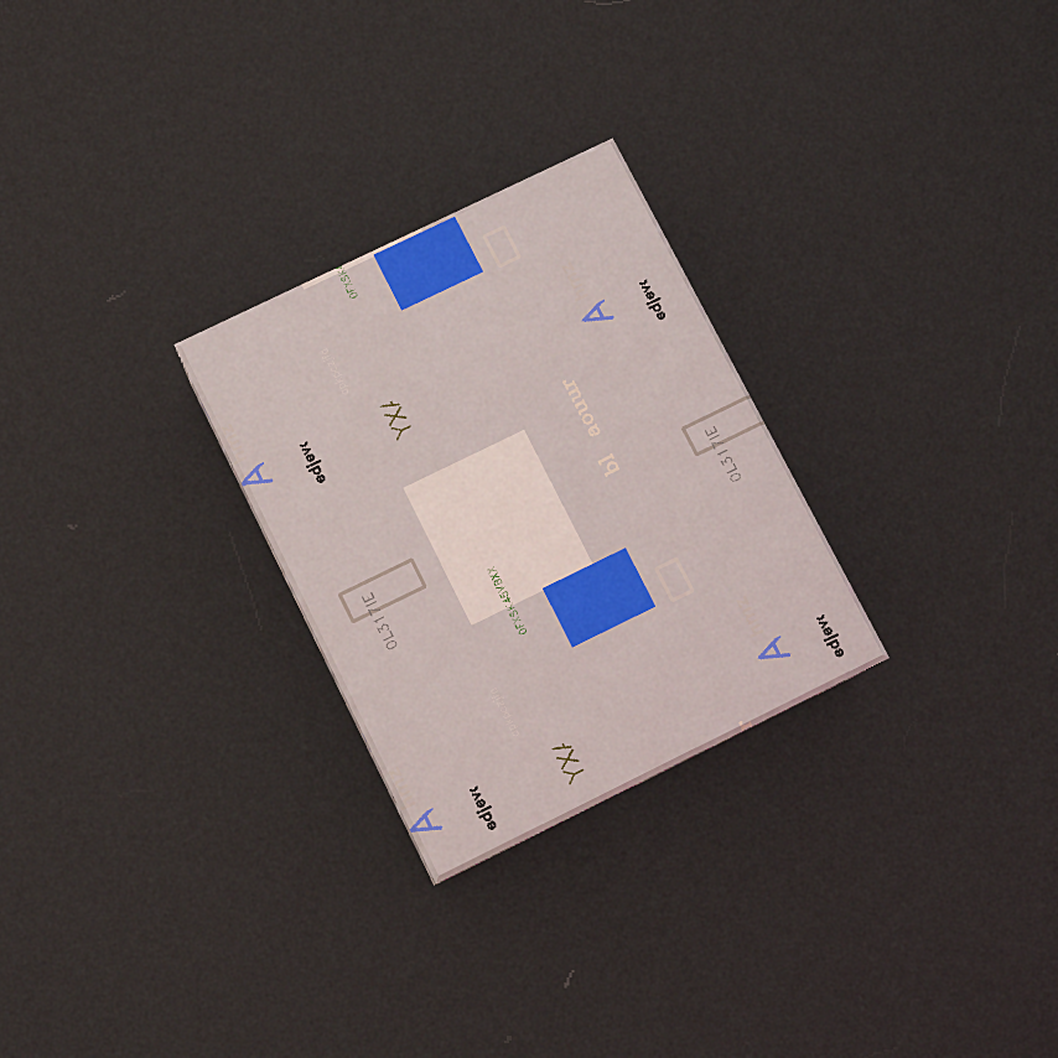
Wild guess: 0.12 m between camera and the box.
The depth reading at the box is 0.303 m.
